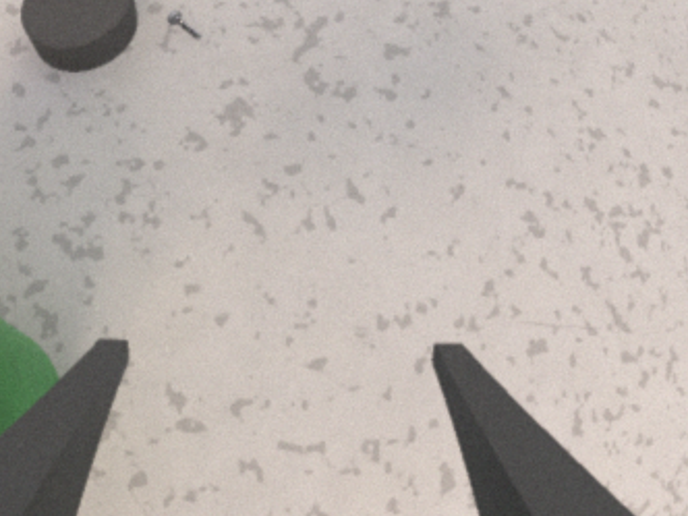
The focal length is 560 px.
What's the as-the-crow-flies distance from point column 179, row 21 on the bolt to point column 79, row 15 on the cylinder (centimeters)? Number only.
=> 4.4
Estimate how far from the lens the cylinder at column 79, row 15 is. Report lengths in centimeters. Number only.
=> 19.4
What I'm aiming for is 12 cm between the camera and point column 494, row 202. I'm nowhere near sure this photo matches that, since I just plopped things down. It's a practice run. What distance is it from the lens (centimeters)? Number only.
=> 23.2
